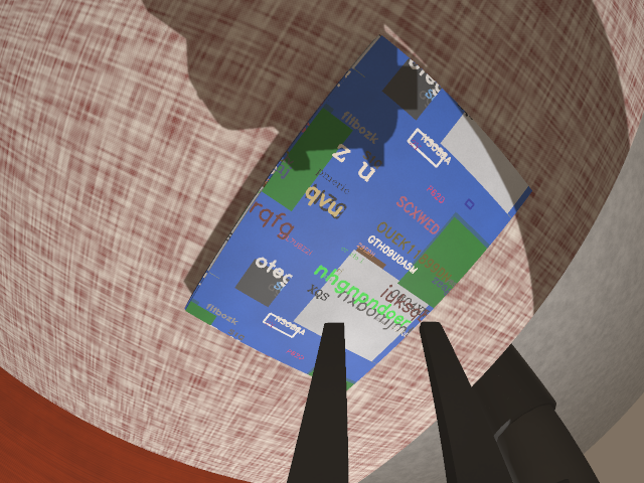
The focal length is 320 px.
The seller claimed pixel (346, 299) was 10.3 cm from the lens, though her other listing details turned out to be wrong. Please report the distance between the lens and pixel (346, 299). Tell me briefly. I'd say 17.4 cm.
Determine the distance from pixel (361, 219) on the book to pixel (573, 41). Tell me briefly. It's about 19.5 cm.
